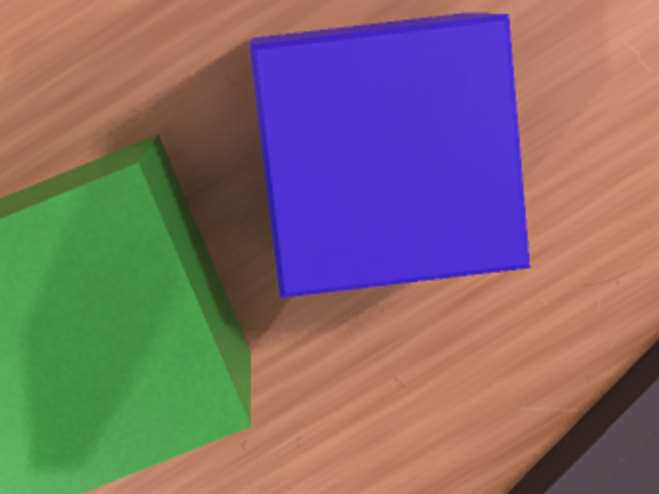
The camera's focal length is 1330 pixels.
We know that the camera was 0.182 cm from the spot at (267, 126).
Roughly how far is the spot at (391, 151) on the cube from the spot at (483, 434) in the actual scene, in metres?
0.067 metres
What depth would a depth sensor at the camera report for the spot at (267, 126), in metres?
It looks closer to 0.182 metres, so I'd double-check that 0.182 cm.
